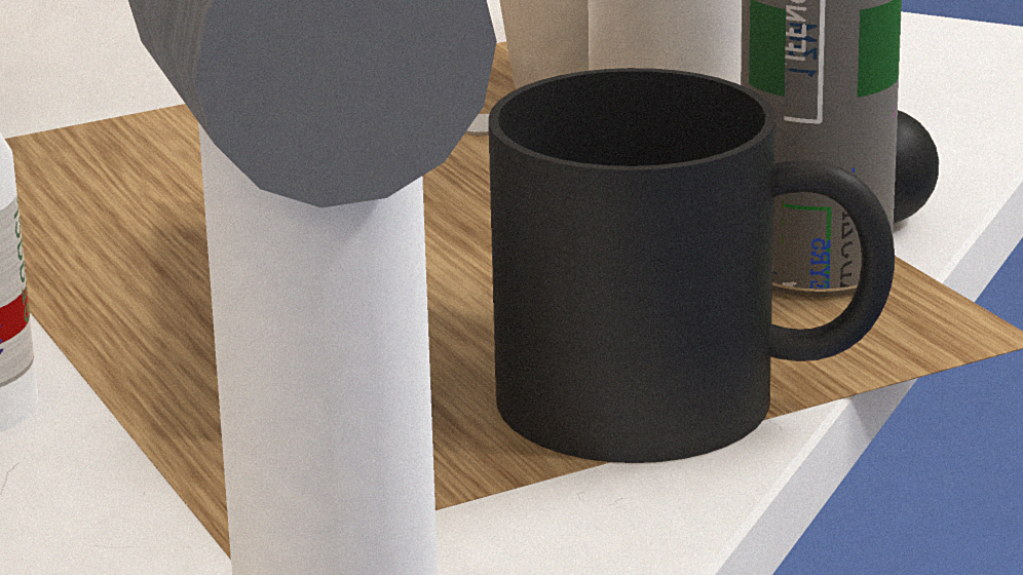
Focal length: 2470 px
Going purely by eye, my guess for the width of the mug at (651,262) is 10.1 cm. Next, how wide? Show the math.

Distance from the camera ≈ 74.7 cm
Endpoints: (492, 269), (893, 258)
Size in the image = √((893 − 492)² + (269 − 258)²) = 401 px
Actual size = distance from the camera × size in the image / focal length = 74.7 × 401 / 2470 = 12.1 cm
